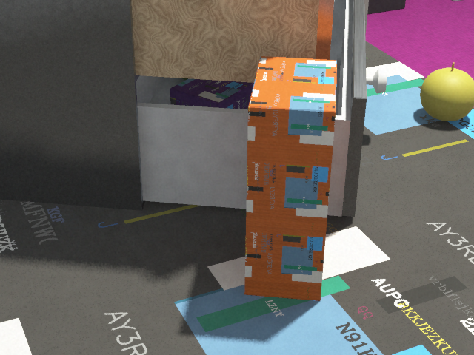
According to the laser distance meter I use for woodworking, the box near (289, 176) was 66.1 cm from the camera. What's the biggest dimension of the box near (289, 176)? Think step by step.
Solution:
Distance from the camera ≈ 66.1 cm (as stated)
Endpoints: (280, 297), (295, 57)
Size in pixels = √((295 − 280)² + (297 − 57)²) = 240 px
Focal length ≈ 810 px
True size = distance from the camera × size in pixels / focal length = 66.1 × 240 / 810 = 19.6 cm
